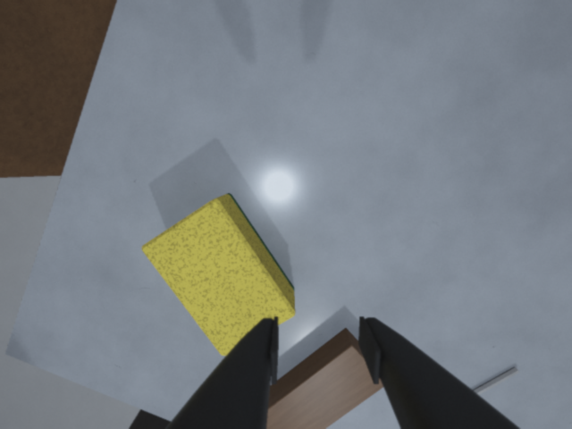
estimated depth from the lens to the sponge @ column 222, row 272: 175 mm.
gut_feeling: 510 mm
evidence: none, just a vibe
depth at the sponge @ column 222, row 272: 175 mm.
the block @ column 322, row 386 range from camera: 209 mm.
